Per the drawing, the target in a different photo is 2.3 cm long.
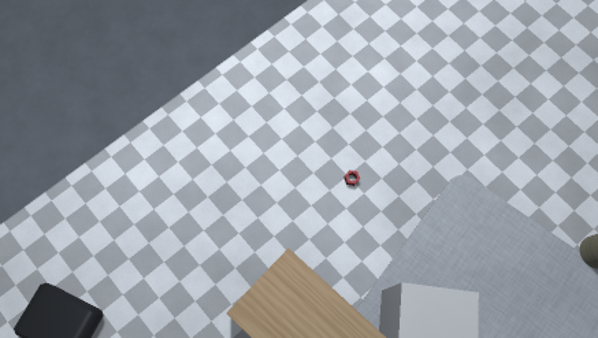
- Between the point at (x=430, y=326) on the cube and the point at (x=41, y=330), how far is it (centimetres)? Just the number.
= 23.6
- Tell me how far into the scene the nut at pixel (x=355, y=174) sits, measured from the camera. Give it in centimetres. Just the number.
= 32.8
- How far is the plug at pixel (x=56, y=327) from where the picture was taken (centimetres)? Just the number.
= 25.6
